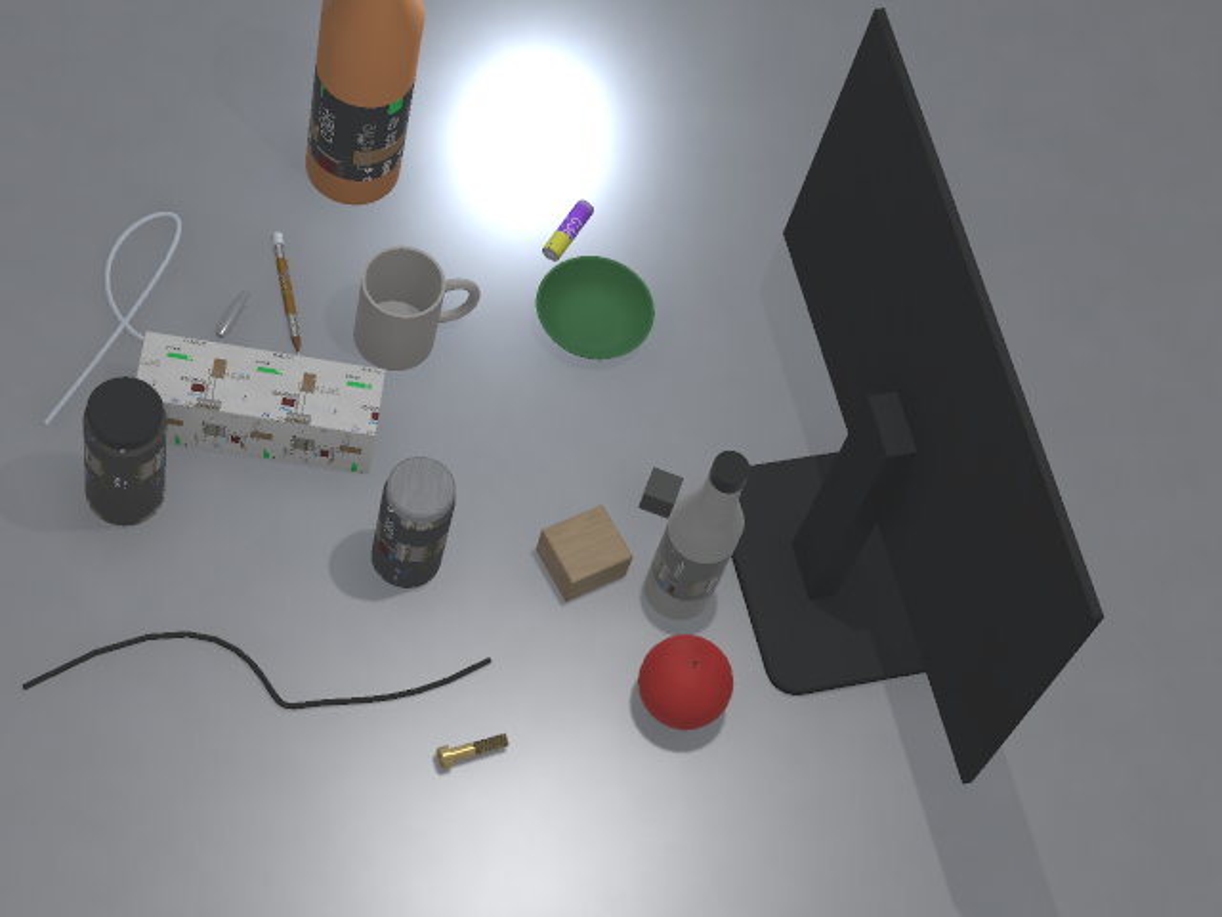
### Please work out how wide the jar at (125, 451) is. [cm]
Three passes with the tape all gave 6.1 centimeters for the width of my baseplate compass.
6 centimeters

